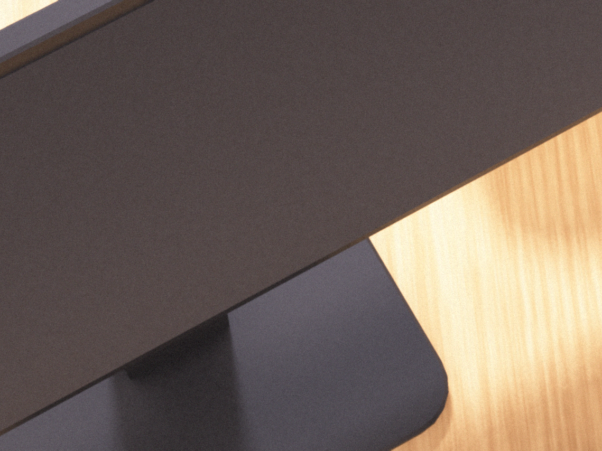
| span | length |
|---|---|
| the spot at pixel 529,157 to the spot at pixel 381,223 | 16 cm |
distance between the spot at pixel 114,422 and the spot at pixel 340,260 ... 15.5 cm
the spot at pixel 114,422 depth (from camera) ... 98.5 cm
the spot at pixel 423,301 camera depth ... 101.5 cm
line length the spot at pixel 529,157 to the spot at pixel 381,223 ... 16 cm
